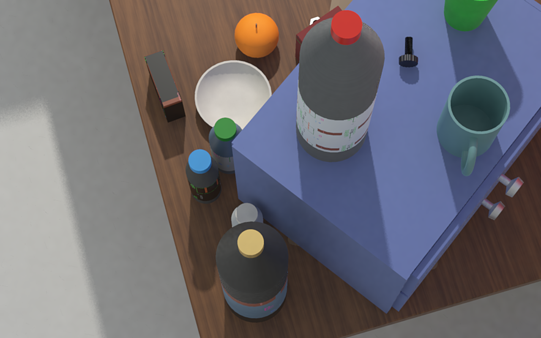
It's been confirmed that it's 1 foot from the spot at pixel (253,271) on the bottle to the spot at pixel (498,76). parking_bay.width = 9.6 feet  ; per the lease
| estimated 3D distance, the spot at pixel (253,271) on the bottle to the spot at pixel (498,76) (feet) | 1 |
